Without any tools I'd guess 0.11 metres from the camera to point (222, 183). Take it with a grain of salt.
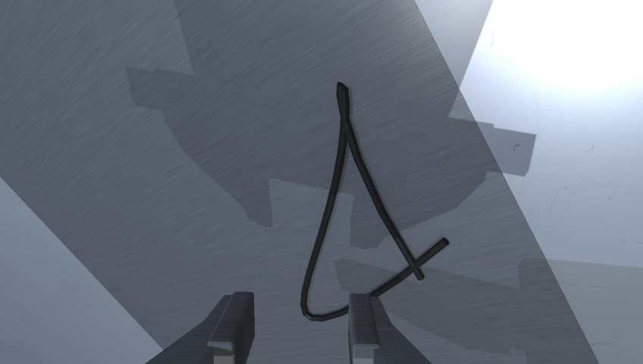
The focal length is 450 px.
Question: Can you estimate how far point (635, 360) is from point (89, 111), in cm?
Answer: About 25.9 cm

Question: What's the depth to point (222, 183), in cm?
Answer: About 20.5 cm

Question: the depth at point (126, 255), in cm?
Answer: About 26.4 cm

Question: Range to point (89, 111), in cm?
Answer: About 21 cm

